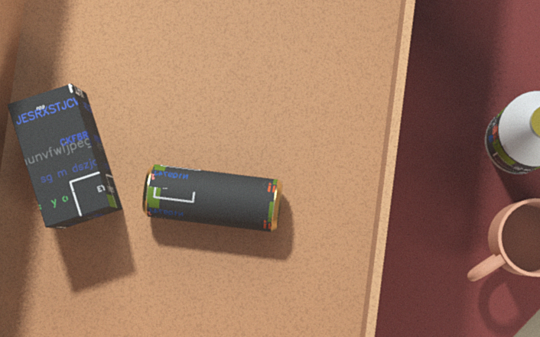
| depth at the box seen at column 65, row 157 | 1.34 m |
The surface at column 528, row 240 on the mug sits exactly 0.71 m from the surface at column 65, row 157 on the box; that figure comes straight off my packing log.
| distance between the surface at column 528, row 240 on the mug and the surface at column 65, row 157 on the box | 0.71 m |
